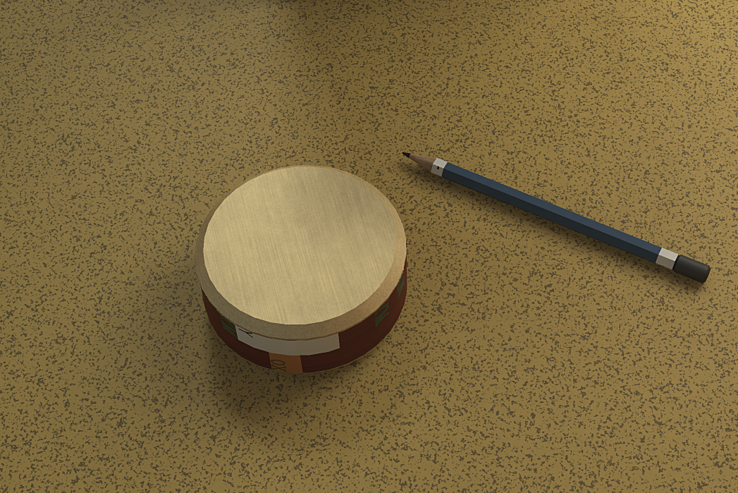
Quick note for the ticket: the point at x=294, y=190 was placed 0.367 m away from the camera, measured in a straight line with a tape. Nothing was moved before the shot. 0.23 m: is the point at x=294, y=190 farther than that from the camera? yes
